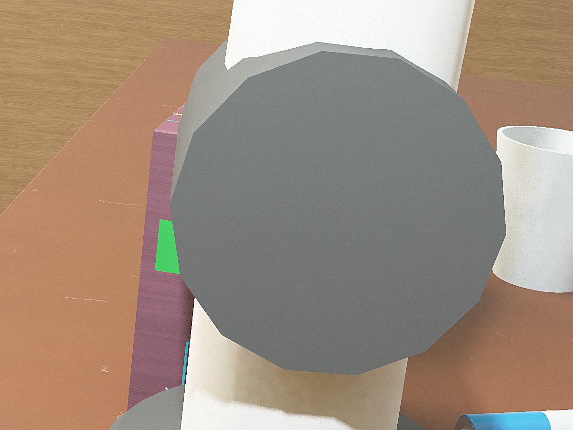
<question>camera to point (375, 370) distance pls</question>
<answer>39.4 centimeters.</answer>
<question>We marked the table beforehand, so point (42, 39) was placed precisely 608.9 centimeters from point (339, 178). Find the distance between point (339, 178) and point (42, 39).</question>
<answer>608.9 centimeters.</answer>
